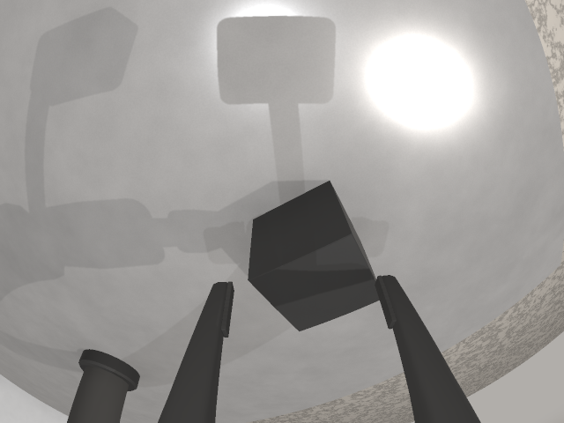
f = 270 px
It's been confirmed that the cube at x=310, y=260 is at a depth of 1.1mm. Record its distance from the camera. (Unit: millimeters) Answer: Roughly 116mm. The 1.1mm figure must have the wrong number or unit.
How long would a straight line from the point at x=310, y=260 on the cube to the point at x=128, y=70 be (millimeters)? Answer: Around 132mm.
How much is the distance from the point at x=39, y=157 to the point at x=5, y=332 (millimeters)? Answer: Around 454mm, point to point.
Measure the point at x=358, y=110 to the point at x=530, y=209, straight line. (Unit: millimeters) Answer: roughly 190mm
